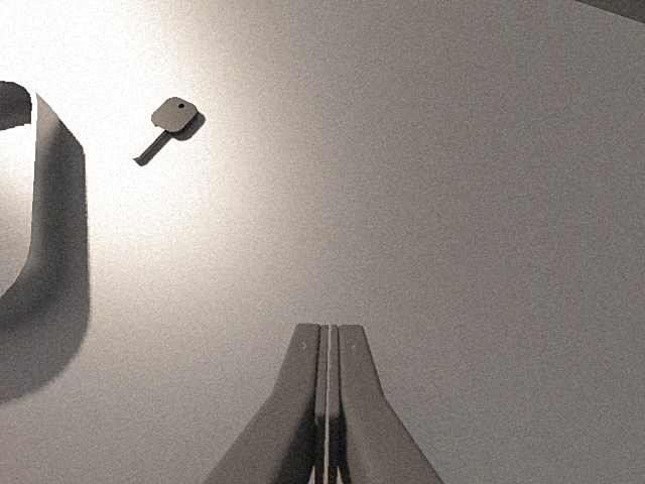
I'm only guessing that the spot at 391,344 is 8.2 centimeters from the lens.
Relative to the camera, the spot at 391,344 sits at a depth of 16.3 centimeters.
